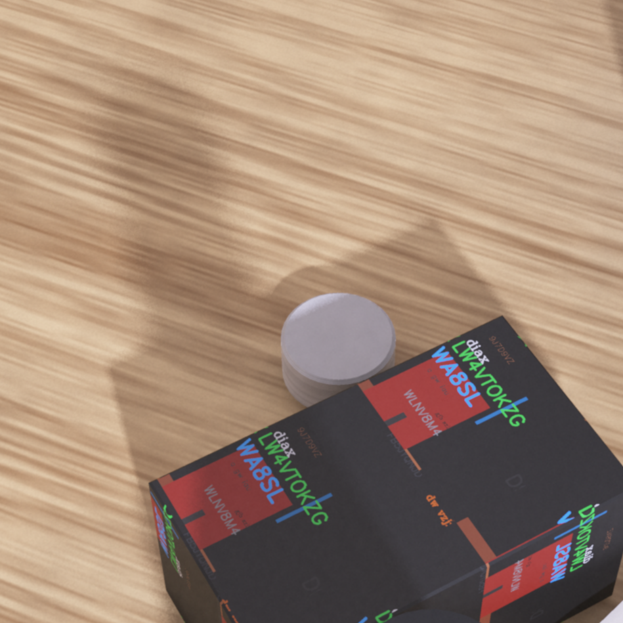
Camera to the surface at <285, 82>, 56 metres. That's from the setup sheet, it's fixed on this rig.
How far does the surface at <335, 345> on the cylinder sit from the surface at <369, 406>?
0.074 metres

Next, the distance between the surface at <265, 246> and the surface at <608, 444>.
0.149 metres

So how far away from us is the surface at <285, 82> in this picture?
That 56 metres doesn't fit this picture. I'd estimate 0.7 metres.

